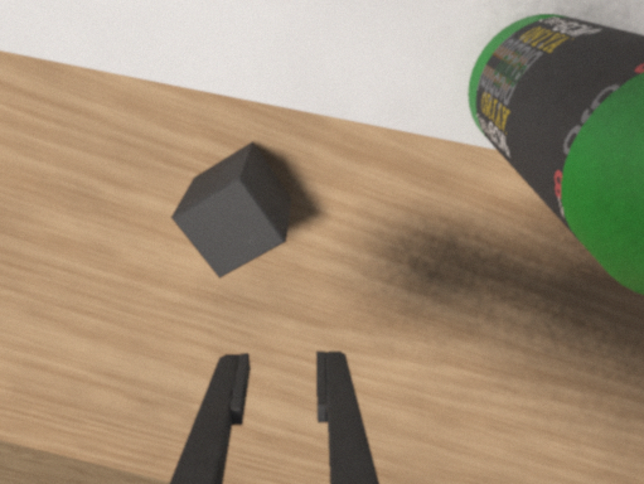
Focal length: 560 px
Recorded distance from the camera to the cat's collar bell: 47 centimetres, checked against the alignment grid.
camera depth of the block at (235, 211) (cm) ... 23
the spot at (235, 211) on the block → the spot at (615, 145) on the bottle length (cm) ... 14
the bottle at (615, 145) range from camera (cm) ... 13
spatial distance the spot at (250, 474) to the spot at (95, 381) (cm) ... 12
